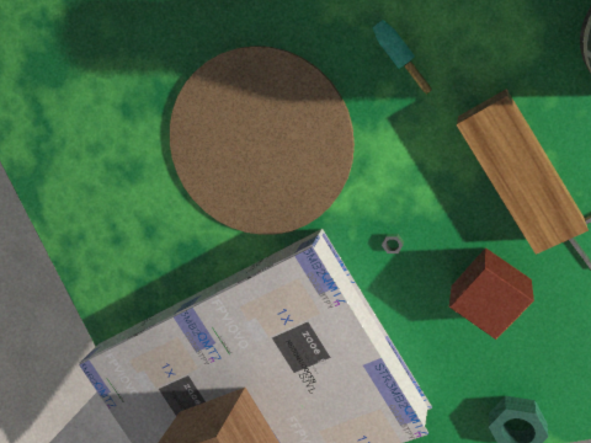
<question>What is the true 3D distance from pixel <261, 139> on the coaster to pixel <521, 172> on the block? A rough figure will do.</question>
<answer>Approx. 5 inches.</answer>
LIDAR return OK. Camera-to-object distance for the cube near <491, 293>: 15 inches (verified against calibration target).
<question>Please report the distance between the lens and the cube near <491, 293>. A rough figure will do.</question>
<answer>15 inches.</answer>
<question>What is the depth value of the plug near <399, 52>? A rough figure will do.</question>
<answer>Approx. 15 inches.</answer>
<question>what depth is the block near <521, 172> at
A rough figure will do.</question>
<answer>Approx. 14 inches.</answer>
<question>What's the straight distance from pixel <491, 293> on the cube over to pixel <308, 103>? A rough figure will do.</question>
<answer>Approx. 5 inches.</answer>
